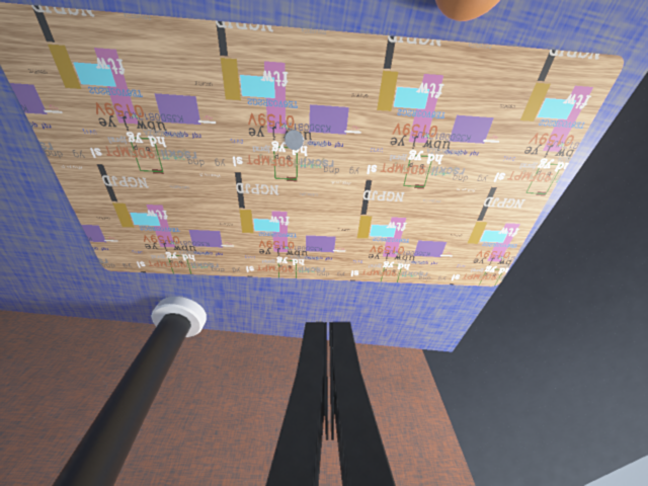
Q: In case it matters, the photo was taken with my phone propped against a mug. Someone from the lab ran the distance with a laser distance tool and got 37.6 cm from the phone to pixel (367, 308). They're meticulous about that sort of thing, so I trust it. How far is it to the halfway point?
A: 18.8 cm
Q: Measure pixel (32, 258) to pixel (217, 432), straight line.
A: 34 cm
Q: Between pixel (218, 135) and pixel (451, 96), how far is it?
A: 22.4 cm
